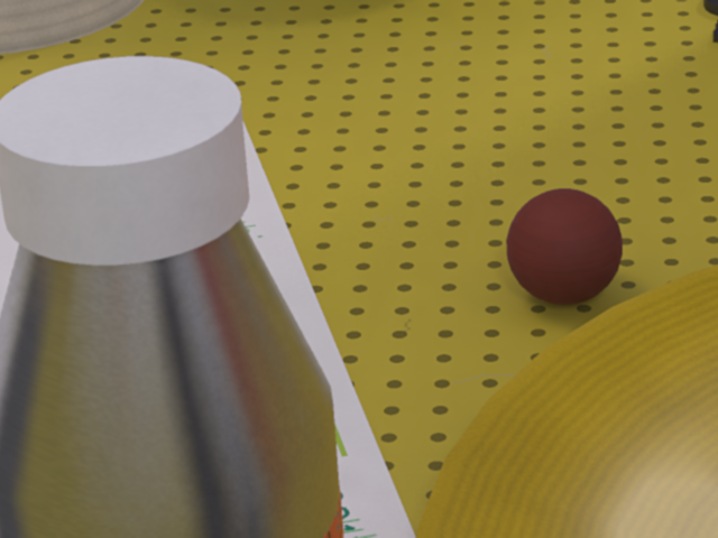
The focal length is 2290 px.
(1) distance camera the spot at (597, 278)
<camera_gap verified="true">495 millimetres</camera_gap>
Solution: 495 millimetres
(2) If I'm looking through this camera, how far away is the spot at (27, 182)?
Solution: 266 millimetres
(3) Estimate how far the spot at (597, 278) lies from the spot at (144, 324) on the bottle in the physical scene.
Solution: 236 millimetres
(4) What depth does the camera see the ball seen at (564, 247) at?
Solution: 491 millimetres
